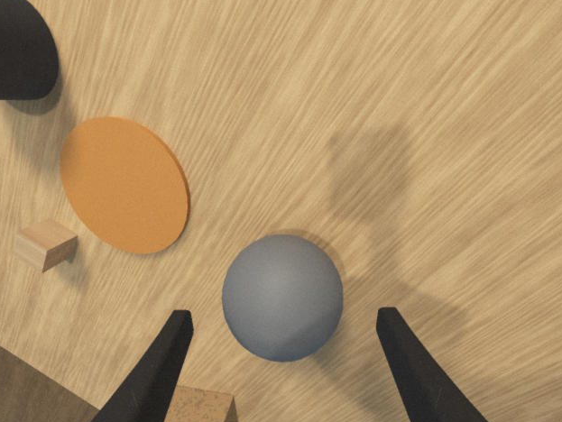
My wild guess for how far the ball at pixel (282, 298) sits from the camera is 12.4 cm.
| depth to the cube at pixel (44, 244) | 18.2 cm |
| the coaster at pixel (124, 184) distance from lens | 17.2 cm |
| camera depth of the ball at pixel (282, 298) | 11.4 cm |
